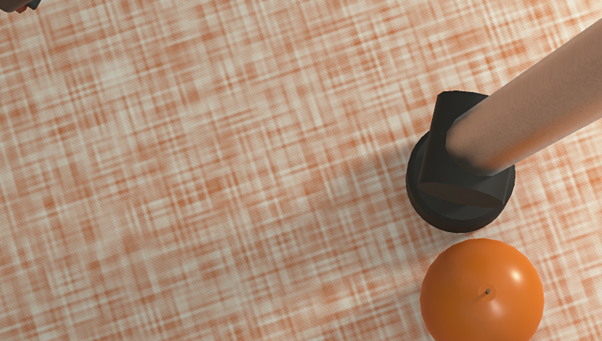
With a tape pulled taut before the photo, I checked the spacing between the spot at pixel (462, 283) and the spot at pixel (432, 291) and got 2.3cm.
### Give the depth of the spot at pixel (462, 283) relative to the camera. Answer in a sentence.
The camera is 112.8cm from the spot at pixel (462, 283).

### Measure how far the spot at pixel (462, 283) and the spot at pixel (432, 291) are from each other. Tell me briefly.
2.3cm

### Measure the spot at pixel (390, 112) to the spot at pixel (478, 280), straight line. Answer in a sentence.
It comes to 15.9cm.

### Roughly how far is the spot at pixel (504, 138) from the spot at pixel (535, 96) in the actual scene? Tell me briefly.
Straight line: 7.5cm.

